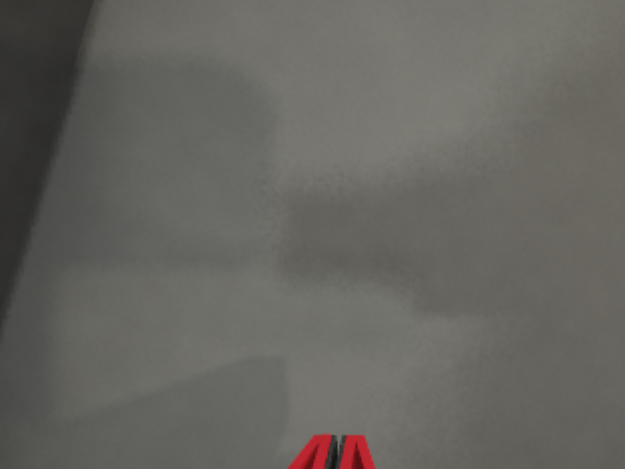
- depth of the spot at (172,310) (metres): 0.2
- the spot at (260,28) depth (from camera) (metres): 0.174
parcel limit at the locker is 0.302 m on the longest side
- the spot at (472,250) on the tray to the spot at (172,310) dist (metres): 0.081
